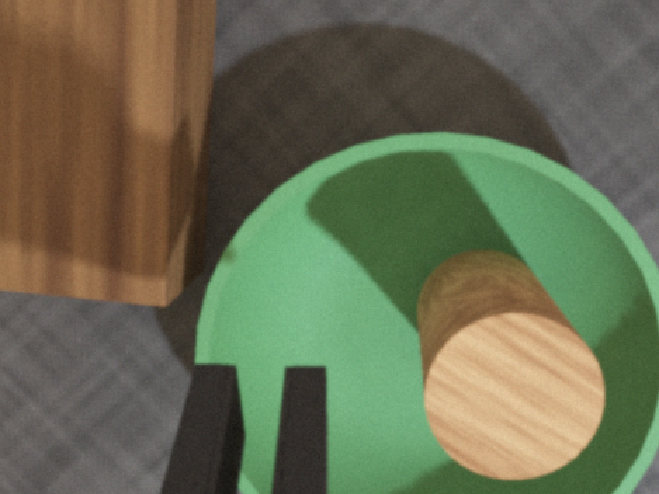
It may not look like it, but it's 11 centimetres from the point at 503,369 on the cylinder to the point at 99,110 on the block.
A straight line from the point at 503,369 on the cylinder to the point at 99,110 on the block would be 11 centimetres long.
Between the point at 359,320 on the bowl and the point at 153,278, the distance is 6.4 centimetres.
